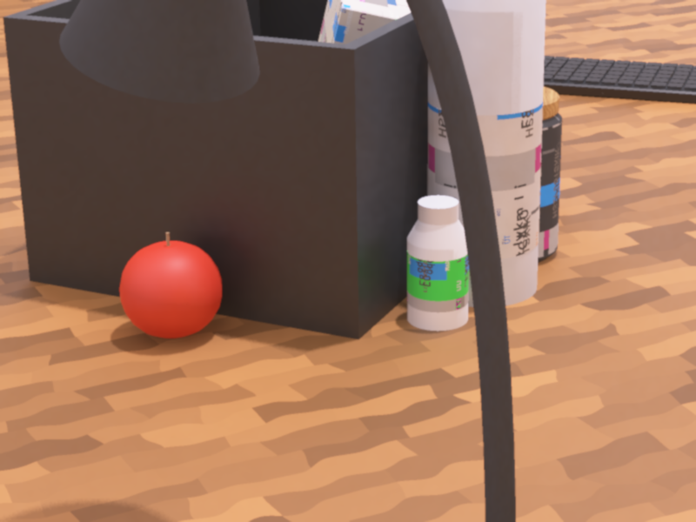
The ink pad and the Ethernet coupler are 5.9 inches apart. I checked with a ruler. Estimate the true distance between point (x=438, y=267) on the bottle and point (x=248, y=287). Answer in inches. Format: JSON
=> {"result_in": 5.8}
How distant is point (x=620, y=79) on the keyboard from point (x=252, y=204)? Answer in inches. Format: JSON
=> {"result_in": 30.3}
